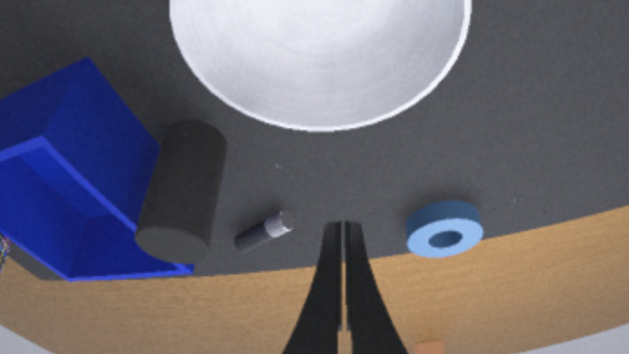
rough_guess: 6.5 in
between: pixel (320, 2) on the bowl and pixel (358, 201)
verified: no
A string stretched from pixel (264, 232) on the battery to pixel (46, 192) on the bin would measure 8.3 in.
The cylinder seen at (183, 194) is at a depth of 10.2 in.
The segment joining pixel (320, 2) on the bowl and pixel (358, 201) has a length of 7.5 in.
